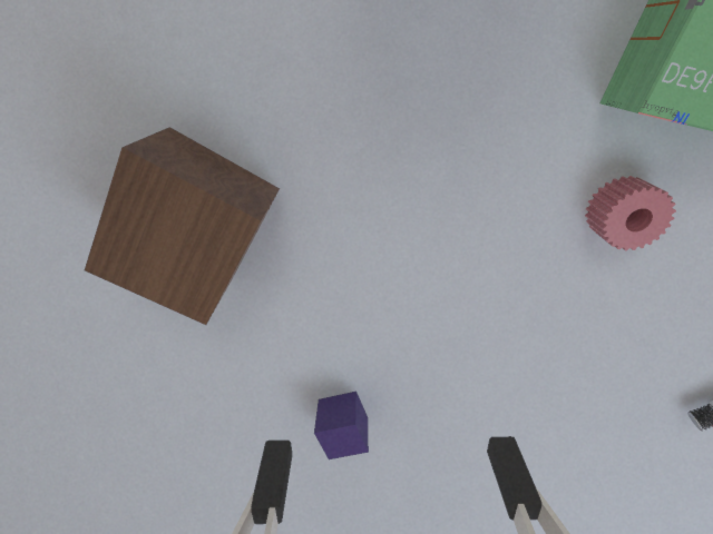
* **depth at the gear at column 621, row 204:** 0.19 m
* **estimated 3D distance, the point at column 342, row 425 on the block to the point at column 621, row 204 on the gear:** 0.2 m
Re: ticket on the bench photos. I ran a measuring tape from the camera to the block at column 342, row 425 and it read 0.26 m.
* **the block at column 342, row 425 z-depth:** 0.26 m
